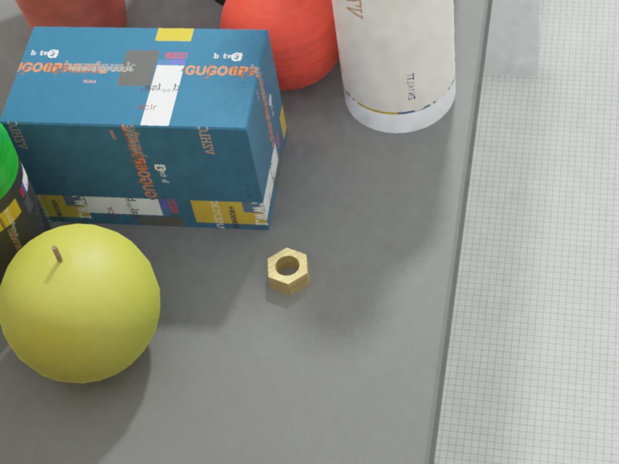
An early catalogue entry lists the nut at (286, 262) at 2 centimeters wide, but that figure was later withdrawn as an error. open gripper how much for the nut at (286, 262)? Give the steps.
Depth ≈ 61.8 cm
Endpoints: (268, 272), (308, 270)
Span in the image = √((308 − 268)² + (272 − 270)²) = 40 px
Focal length ≈ 1260 px
Physical span = depth × span in the image / focal length = 61.8 × 40 / 1260 = 2.0 cm
